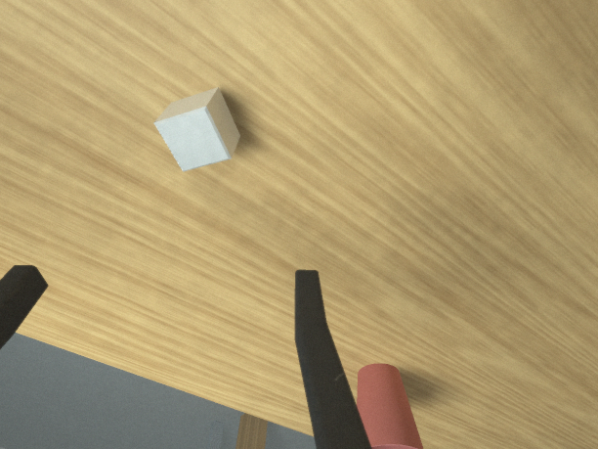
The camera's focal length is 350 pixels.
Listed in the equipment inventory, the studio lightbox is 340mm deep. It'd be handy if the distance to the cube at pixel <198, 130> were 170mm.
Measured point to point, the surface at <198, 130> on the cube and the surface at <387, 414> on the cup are 321mm apart.
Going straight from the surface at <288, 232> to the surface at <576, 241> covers 221mm.
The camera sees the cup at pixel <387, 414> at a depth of 349mm.
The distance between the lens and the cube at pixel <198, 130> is 191mm.
